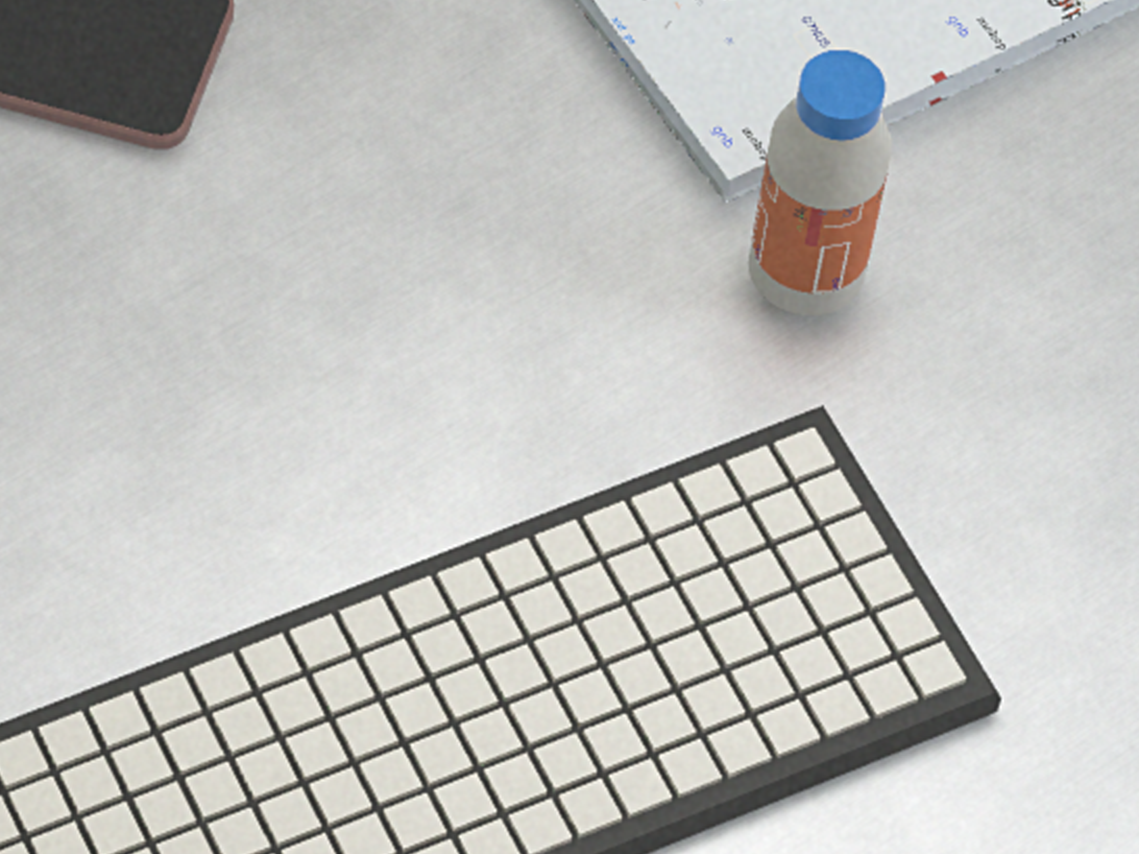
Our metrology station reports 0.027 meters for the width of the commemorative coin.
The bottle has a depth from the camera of 1.8 meters.
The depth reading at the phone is 1.9 meters.
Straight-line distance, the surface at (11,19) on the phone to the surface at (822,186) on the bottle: 0.3 meters.
